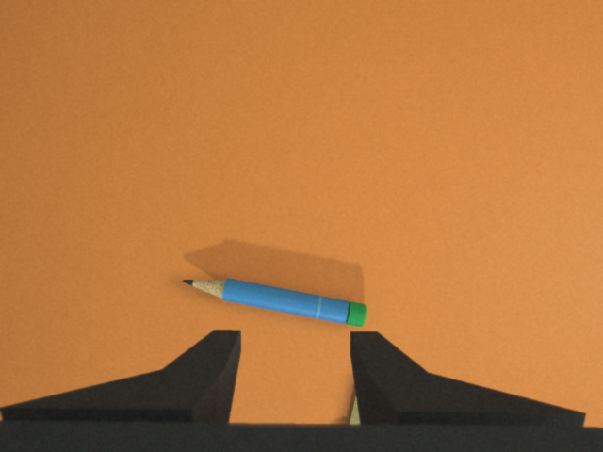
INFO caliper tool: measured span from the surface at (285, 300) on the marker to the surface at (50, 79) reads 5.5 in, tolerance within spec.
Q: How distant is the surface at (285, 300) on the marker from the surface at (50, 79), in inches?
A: 5.5 in
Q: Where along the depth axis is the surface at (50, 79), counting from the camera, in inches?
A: 7.6 in
